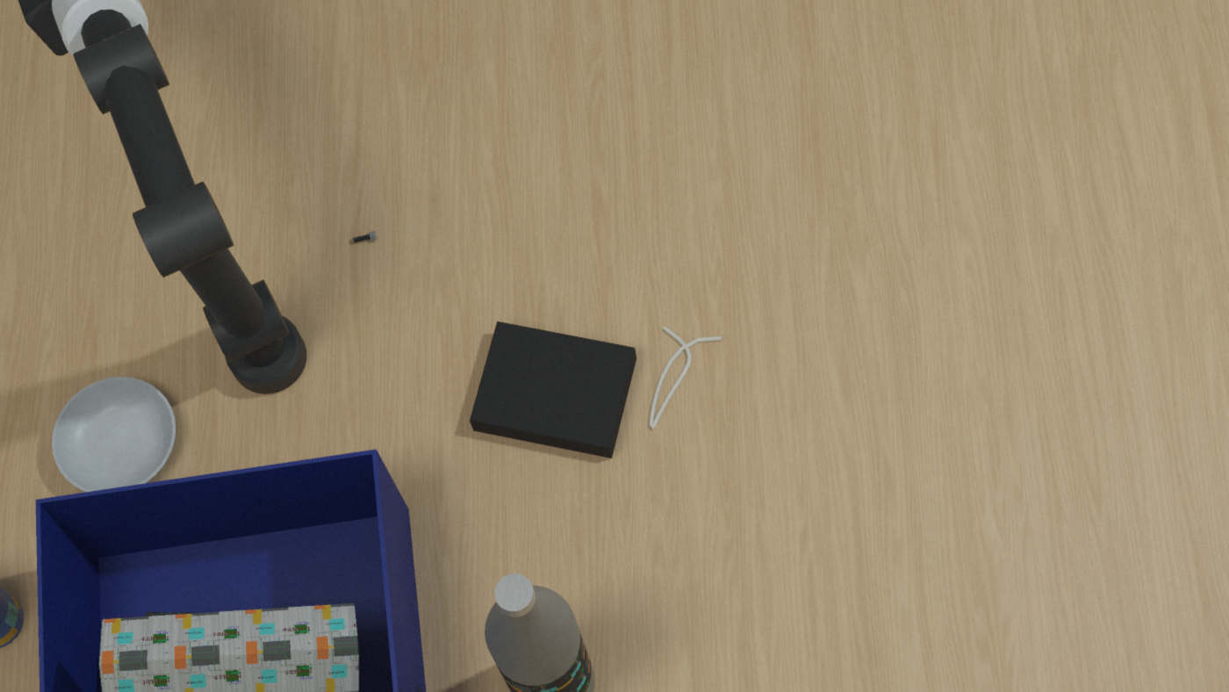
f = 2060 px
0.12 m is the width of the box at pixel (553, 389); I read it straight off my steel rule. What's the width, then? 0.12 m
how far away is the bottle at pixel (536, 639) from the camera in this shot 1.43 m
